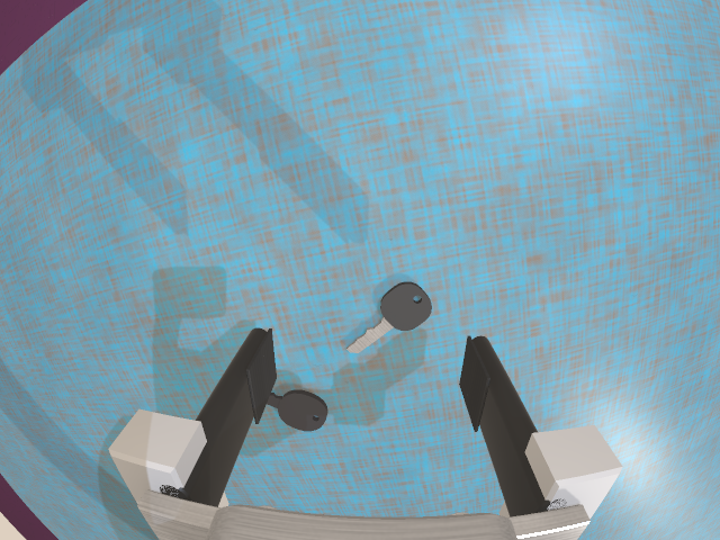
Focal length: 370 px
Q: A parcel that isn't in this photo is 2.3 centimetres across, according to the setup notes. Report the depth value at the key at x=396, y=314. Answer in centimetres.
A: ~16.6 centimetres
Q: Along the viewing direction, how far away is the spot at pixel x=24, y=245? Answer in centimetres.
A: ~17.3 centimetres
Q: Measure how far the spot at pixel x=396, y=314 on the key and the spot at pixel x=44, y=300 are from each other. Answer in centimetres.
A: ~23.3 centimetres
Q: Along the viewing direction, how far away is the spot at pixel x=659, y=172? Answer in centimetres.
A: ~13.7 centimetres
